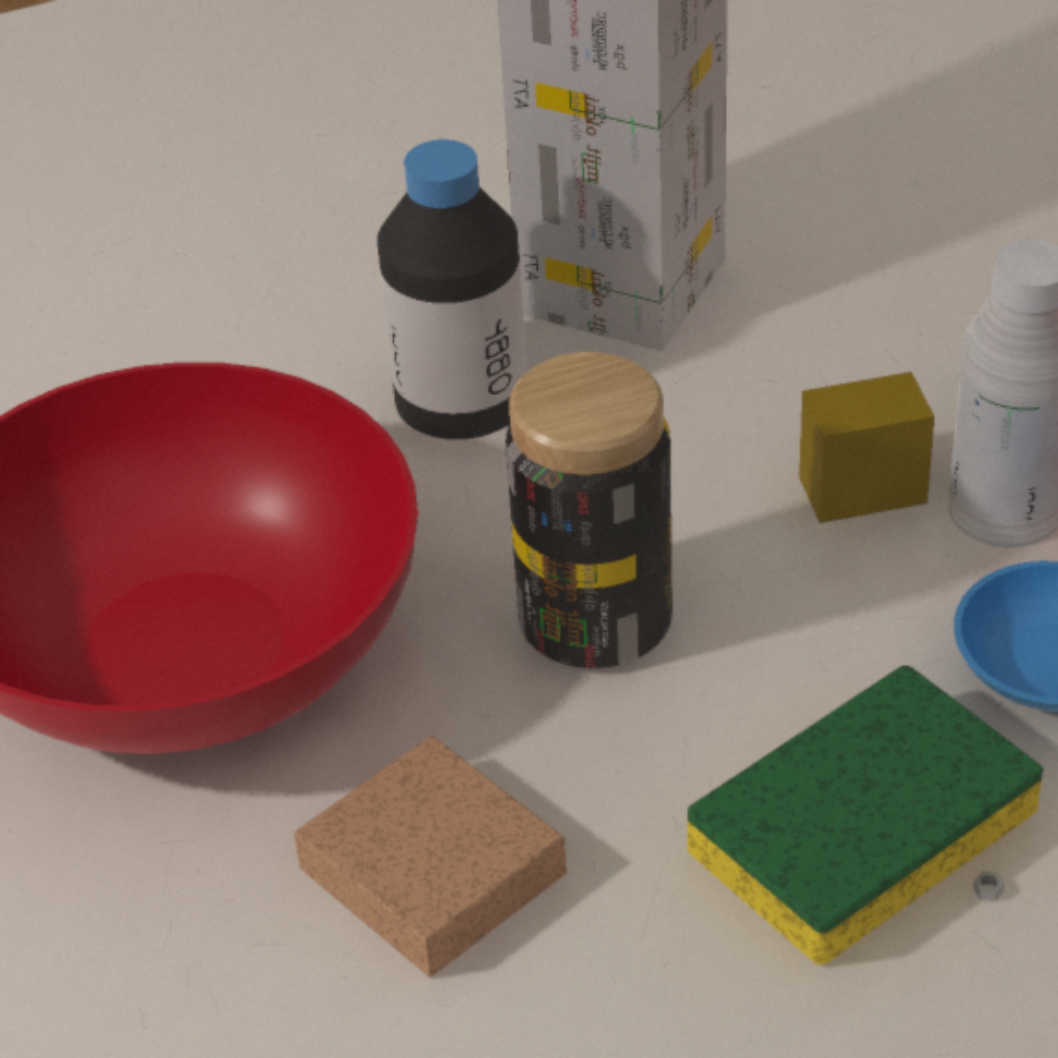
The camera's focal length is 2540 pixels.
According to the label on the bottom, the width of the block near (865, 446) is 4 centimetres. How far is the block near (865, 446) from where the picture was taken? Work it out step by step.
Physical size ≈ 4.0 cm (from the question)
Edge pixels: (800, 458), (931, 435)
Apparent size = √((931 - 800)² + (458 - 435)²) = 133 px
Distance from the camera = focal length × physical size / apparent size = 2540 × 4.0 / 133 = 76.4 cm
